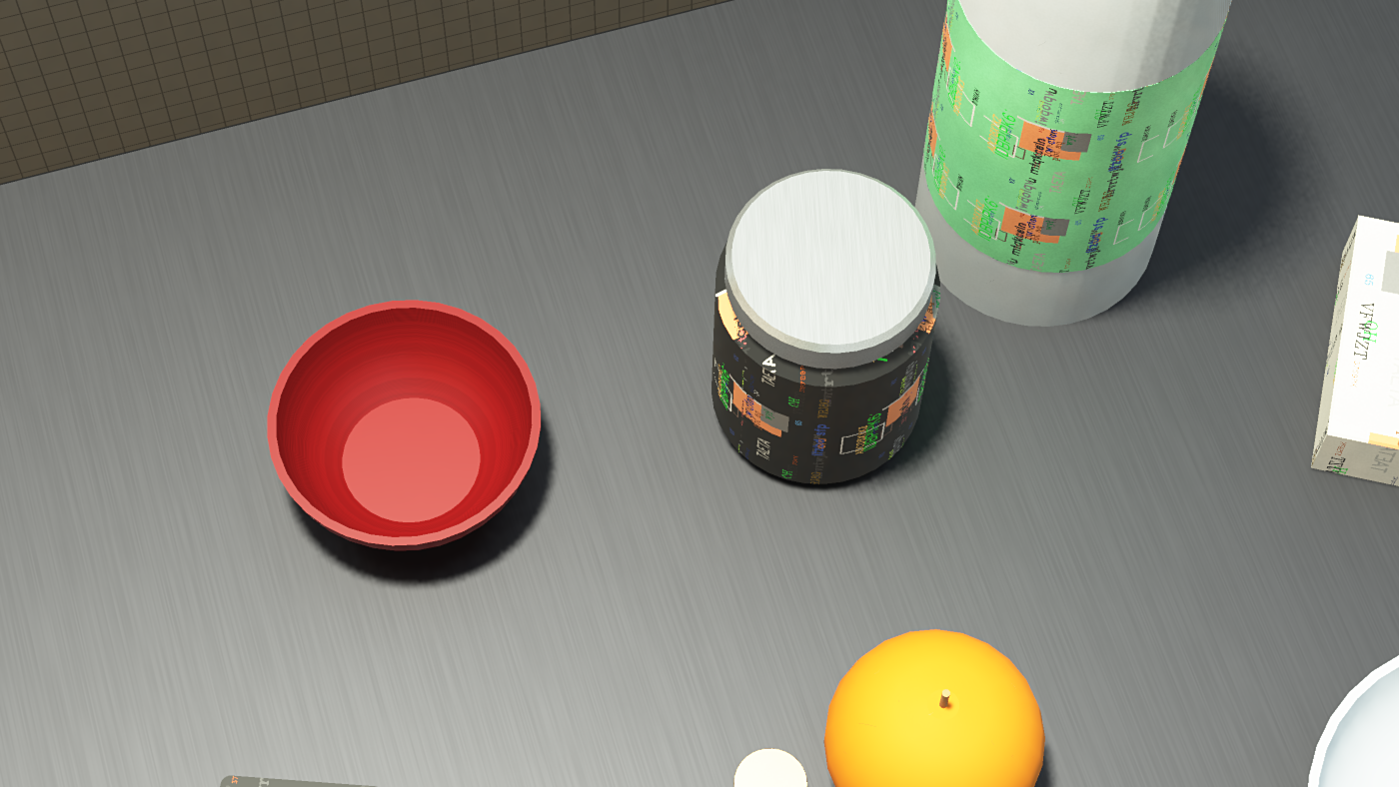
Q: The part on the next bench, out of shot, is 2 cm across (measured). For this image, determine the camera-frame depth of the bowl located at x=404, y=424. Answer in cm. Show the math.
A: Actual size ≈ 9.2 cm
Opposite edges: (311, 517), (498, 330)
Apparent size = √((498 - 311)² + (517 - 330)²) = 264 px
Focal length ≈ 2860 px
Depth = focal length × actual size / apparent size = 2860 × 9.2 / 264 = 99.7 cm
